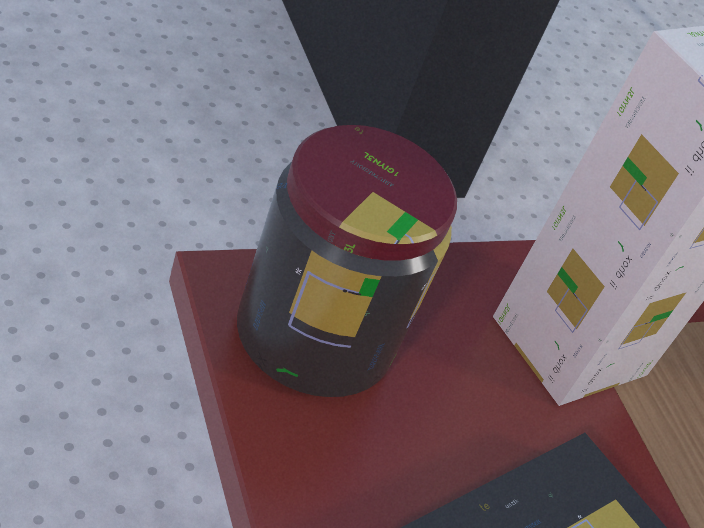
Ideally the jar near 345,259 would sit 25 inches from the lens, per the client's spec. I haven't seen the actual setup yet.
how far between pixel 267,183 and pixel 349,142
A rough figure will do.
Roughly 47 inches
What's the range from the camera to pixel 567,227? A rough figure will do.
Roughly 23 inches
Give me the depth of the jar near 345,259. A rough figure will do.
Roughly 19 inches
